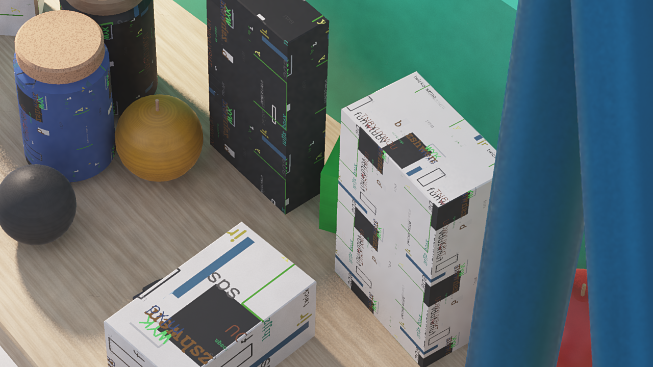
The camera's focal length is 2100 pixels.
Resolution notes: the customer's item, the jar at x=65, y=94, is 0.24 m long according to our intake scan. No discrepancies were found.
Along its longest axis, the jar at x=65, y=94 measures 0.24 m.
